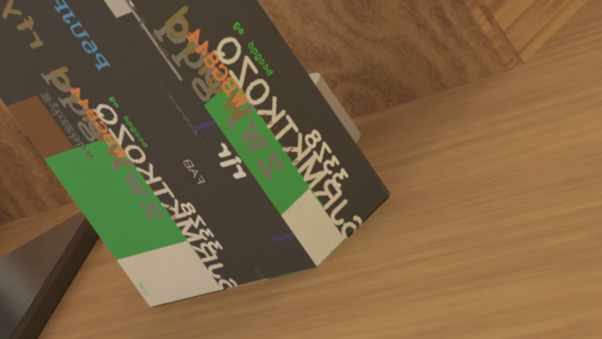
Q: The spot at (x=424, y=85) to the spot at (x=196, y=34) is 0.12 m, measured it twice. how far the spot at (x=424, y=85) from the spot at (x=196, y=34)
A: 0.12 m
